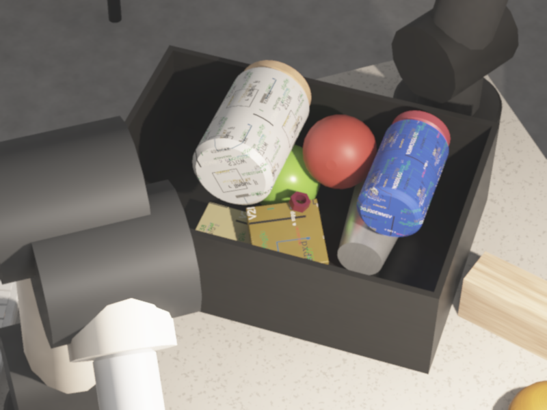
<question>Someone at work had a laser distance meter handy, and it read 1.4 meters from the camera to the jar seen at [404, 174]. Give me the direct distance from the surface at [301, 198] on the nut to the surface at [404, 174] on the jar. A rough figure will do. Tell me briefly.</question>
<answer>0.1 meters</answer>
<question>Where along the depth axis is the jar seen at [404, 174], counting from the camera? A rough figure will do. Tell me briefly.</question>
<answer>Based on your figure, 1.4 meters.</answer>
